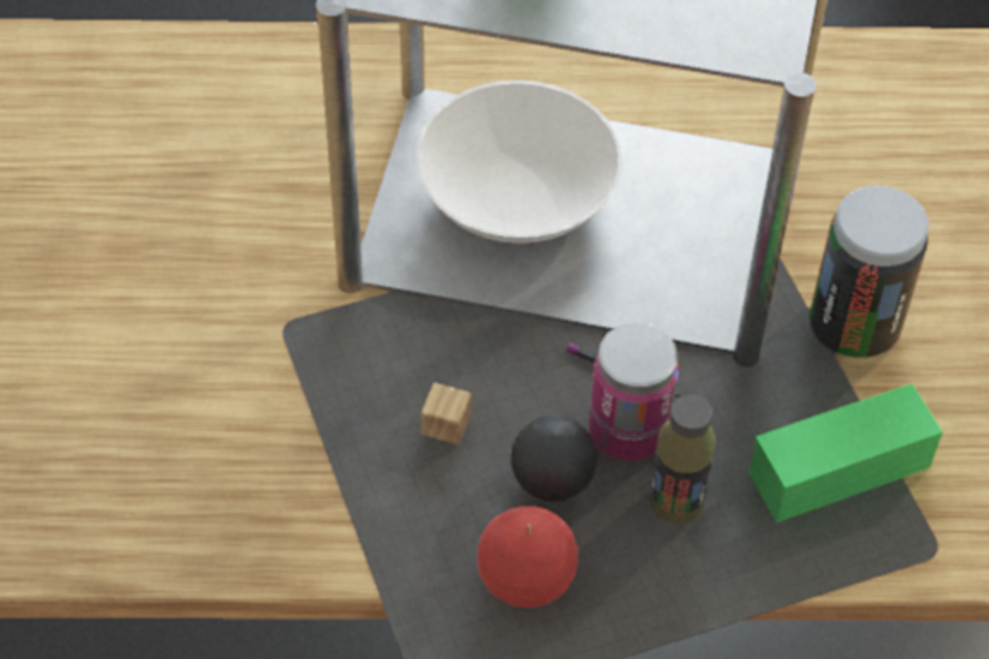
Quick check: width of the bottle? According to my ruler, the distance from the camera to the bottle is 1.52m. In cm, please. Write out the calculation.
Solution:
Depth = 152.0 cm (given)
Opposite edges: (657, 454), (711, 463)
Size in pixels = √((711 − 657)² + (463 − 454)²) = 55 px
Focal length ≈ 2060 px
Real size = depth × size in pixels / focal length = 152.0 × 55 / 2060 = 4.1 cm
